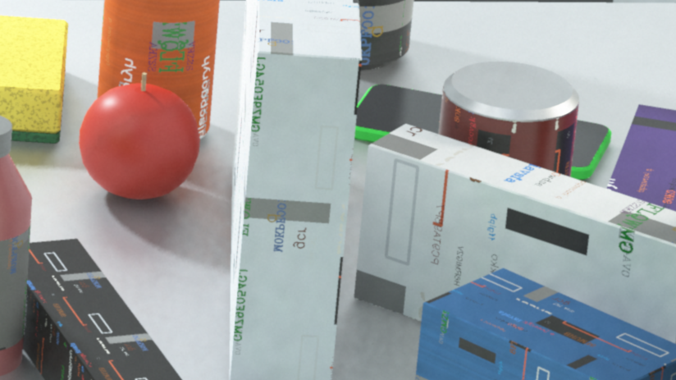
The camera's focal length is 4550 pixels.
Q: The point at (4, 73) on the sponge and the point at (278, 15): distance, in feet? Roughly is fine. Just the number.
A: 1
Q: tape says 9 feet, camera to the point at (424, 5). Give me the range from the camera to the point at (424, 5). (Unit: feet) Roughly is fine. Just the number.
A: 9
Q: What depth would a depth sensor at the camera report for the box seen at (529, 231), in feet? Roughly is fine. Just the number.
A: 8
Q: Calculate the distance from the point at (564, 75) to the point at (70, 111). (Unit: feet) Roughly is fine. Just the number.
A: 1
